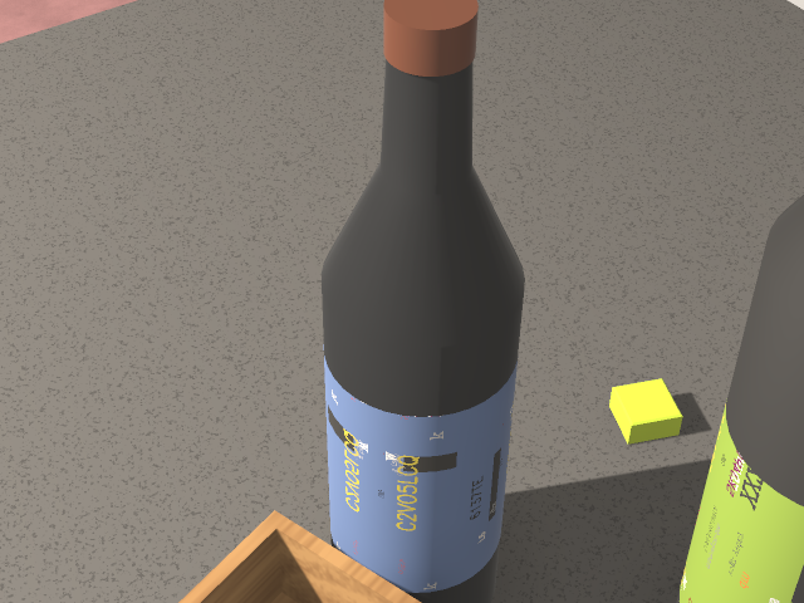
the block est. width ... 3.2 centimetres
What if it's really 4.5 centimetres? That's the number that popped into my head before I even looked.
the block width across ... 3.2 centimetres
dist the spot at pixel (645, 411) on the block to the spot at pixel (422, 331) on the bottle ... 24.6 centimetres
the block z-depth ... 69.8 centimetres
